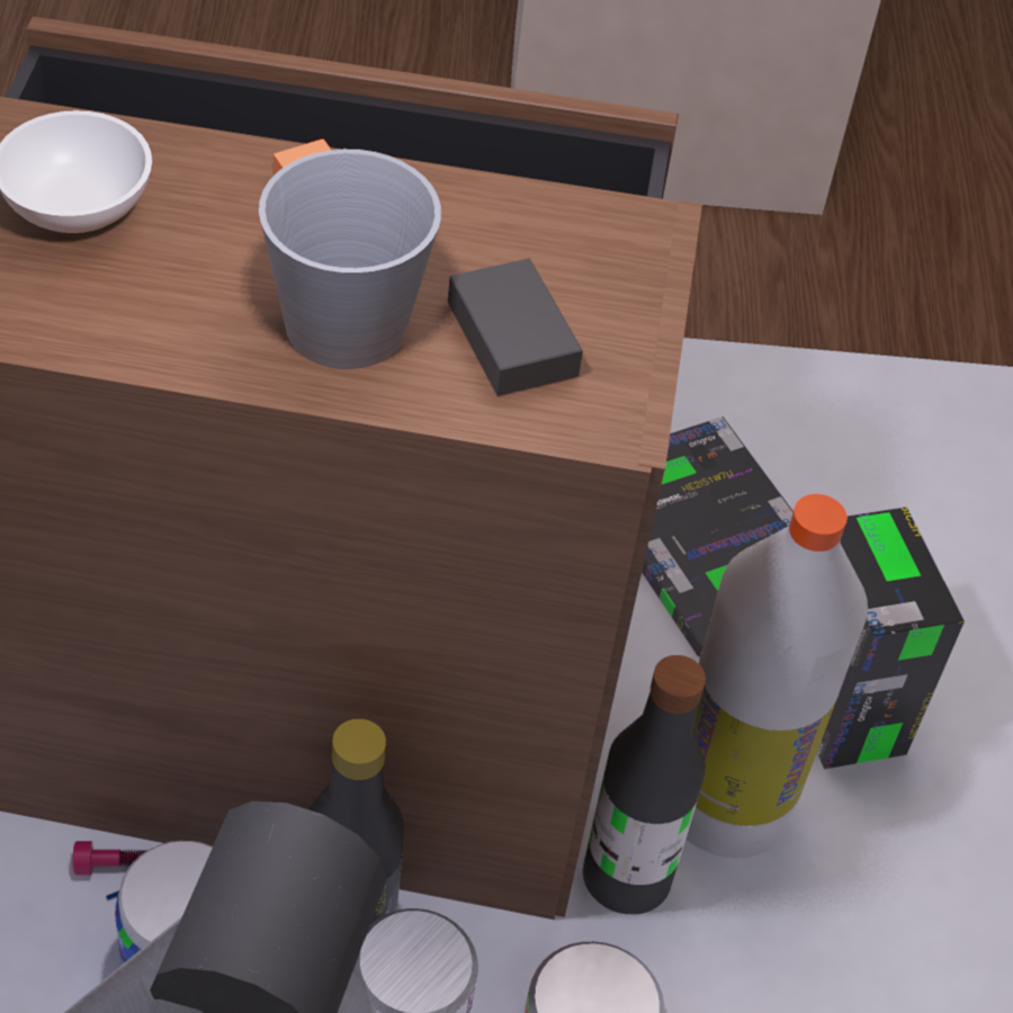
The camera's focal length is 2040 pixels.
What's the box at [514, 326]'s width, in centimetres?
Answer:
4.9 centimetres
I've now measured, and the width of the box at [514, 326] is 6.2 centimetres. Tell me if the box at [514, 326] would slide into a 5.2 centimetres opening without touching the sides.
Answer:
No
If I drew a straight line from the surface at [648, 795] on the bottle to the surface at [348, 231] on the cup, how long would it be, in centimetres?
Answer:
51.9 centimetres
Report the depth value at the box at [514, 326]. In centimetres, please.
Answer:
129.7 centimetres
